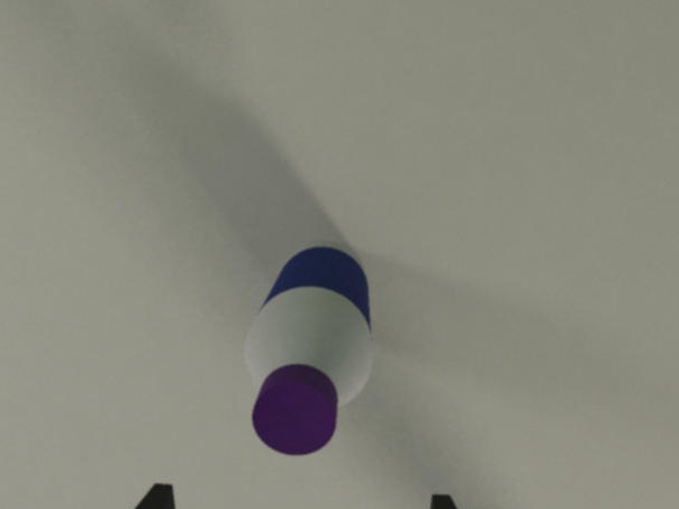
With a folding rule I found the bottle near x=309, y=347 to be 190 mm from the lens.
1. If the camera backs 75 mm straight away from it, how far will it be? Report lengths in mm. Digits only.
265
